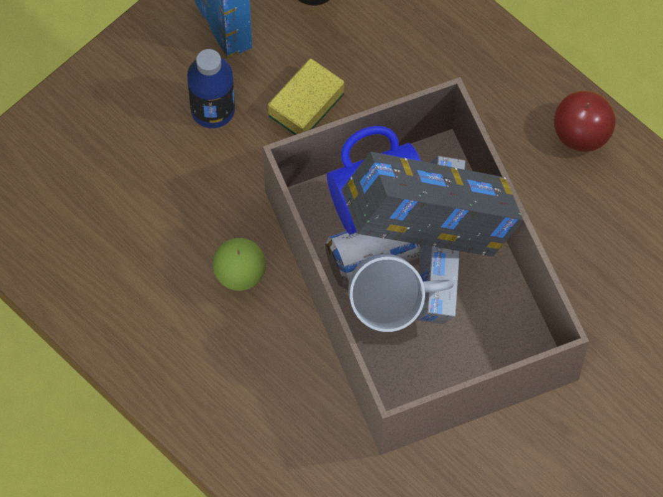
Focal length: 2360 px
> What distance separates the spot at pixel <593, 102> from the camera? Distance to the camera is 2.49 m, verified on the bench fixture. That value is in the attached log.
2.49 m.
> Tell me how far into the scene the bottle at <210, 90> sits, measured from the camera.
Approximately 2.47 m.
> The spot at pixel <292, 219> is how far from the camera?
Approximately 2.4 m.
